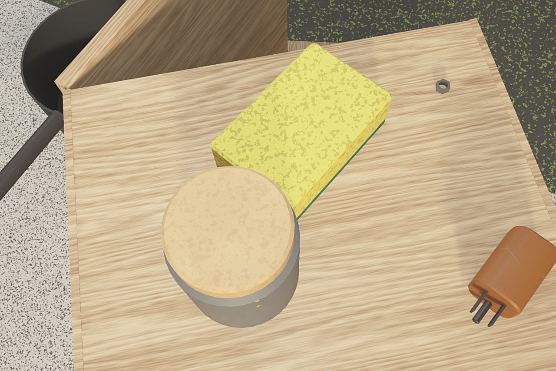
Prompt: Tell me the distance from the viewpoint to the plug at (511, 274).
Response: 329 mm

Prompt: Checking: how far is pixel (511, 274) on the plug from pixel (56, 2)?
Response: 2014 mm

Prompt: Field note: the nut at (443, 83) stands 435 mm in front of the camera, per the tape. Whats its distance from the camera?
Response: 435 mm

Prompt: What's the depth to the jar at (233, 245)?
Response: 285 mm

